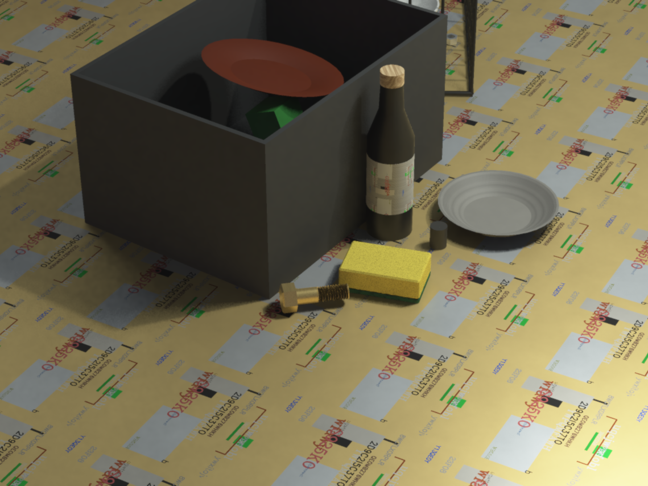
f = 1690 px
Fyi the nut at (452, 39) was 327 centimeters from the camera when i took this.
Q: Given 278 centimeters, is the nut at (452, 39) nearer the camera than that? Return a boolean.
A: False
